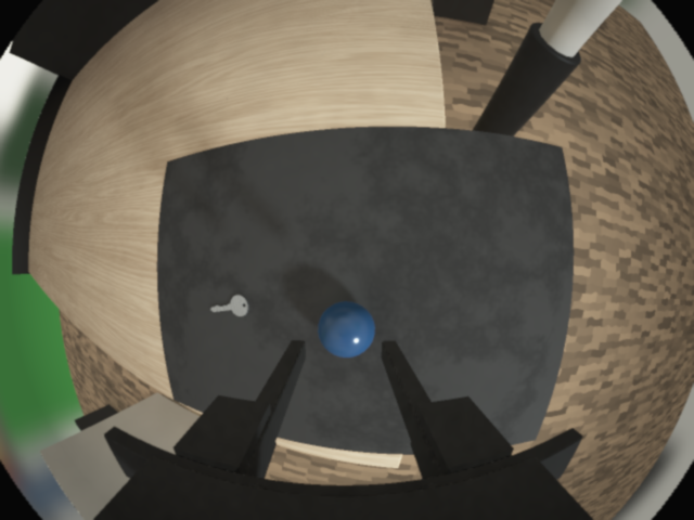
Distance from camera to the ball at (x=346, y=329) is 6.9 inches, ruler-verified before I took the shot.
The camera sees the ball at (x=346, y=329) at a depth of 6.9 inches.
